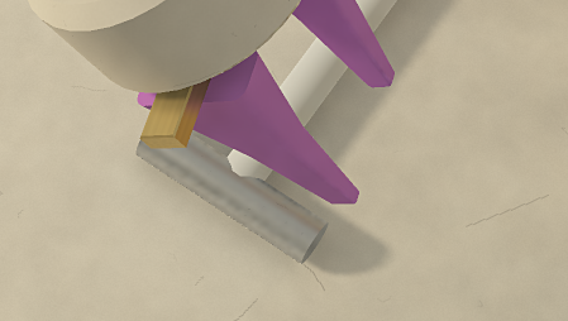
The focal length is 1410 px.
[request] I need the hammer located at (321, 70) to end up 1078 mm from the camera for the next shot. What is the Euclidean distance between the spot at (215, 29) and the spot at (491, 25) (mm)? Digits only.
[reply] 521
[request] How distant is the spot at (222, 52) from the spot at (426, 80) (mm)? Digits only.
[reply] 490
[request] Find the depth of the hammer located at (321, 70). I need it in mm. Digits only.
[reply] 790
